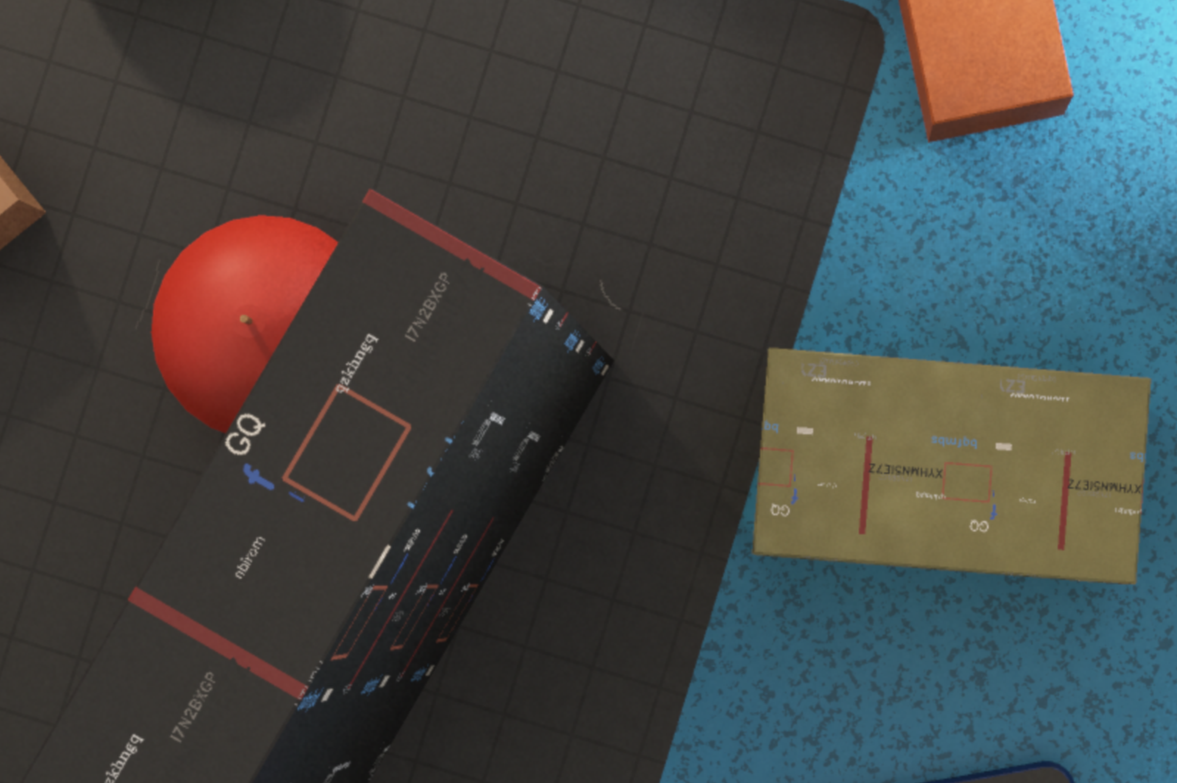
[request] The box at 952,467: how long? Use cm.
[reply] Approximately 12.5cm.
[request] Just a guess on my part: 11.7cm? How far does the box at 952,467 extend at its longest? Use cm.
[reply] Approximately 12.5cm.
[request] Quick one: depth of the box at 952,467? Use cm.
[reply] Approximately 109cm.
